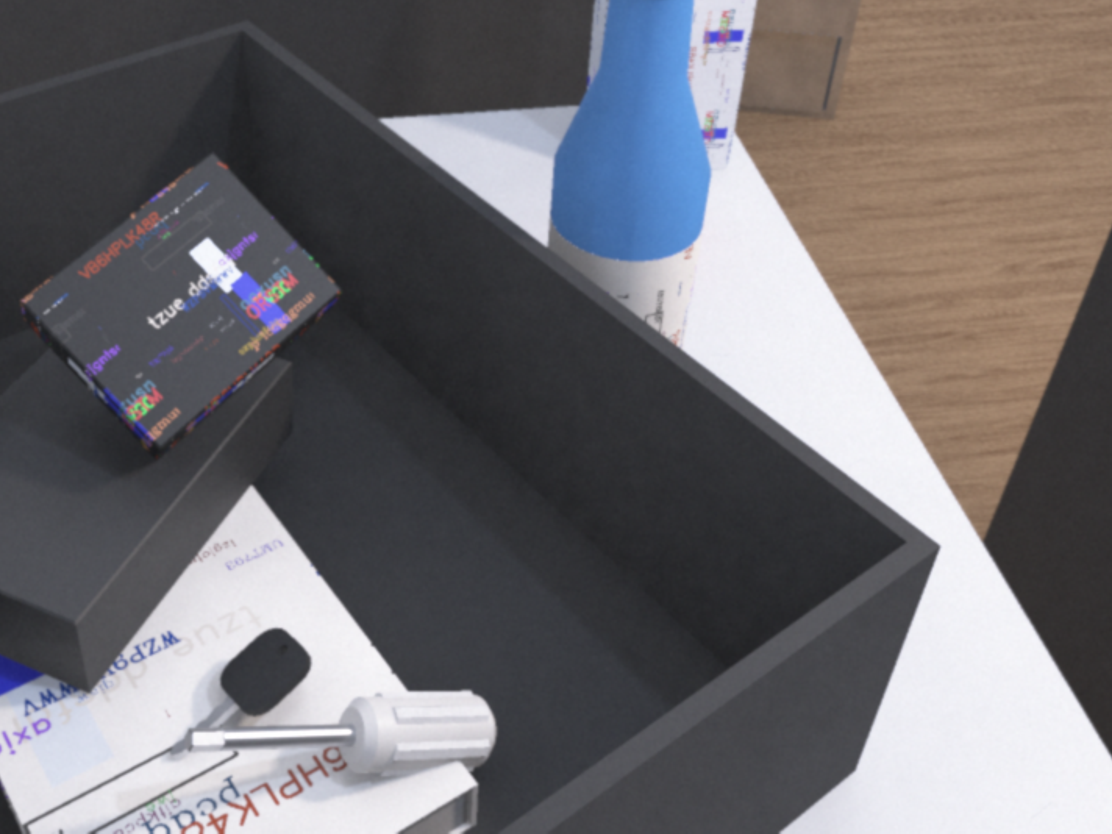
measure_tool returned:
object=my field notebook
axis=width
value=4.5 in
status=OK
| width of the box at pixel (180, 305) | 3.5 in |
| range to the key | 17.2 in |
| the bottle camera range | 18.6 in |
